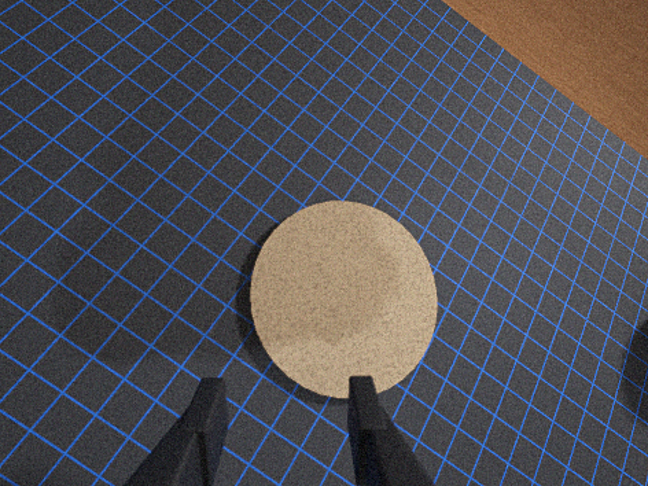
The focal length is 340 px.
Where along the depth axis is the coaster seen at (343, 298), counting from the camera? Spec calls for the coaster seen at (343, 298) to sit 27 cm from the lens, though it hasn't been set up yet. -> 15 cm.
